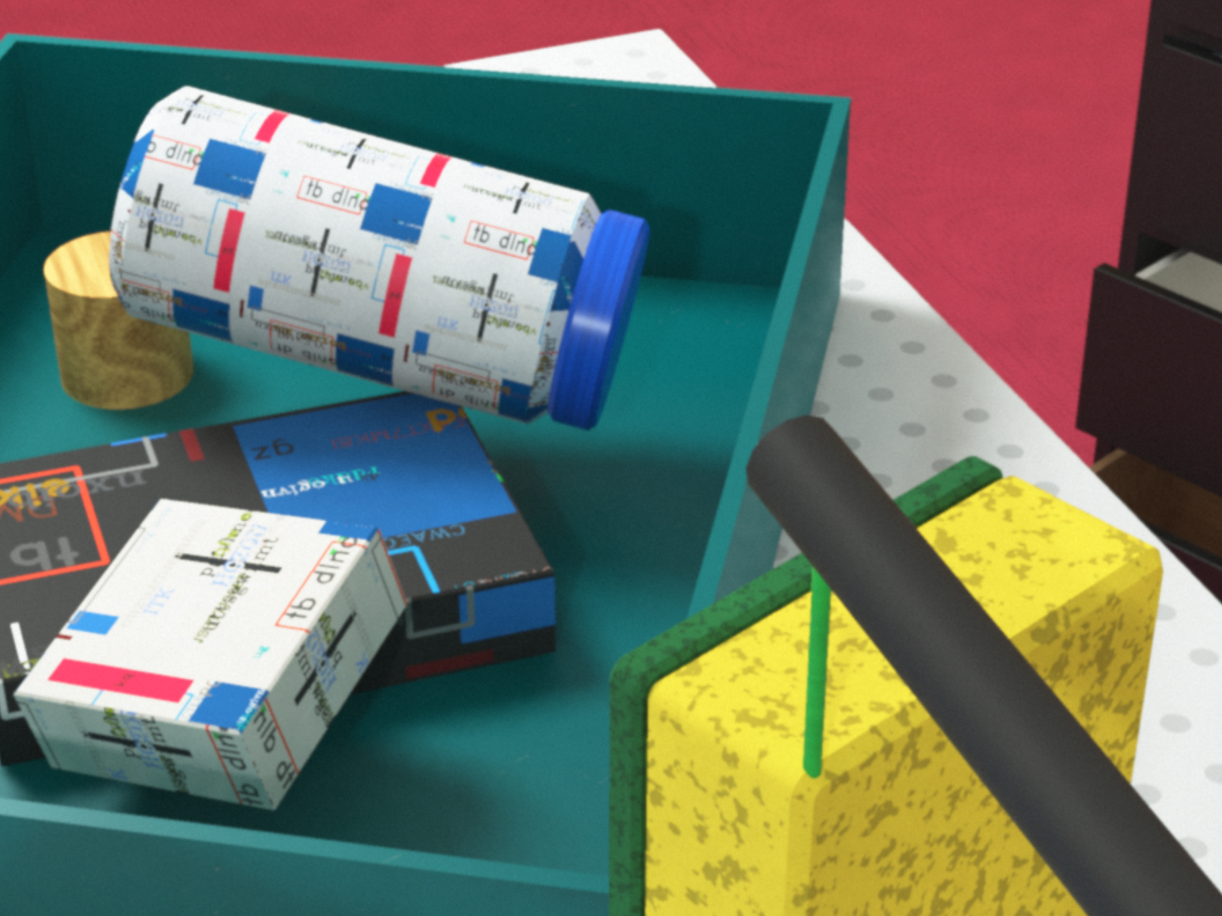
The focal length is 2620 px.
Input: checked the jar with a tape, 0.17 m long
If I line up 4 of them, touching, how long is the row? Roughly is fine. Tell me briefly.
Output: It works out to 0.68 m.
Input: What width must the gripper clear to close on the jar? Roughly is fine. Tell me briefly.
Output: The jar measures 0.08 m across.
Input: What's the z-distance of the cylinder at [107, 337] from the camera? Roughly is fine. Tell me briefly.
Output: The depth at the cylinder at [107, 337] is 0.94 m.
